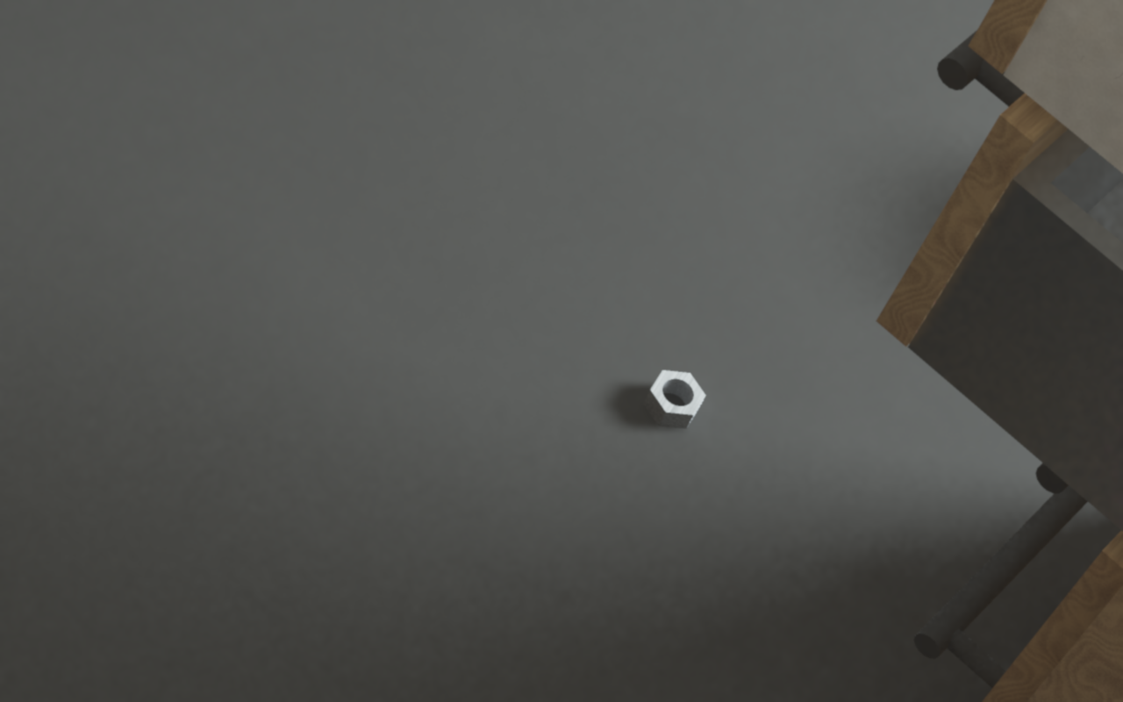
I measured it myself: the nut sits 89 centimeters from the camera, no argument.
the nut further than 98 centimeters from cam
no
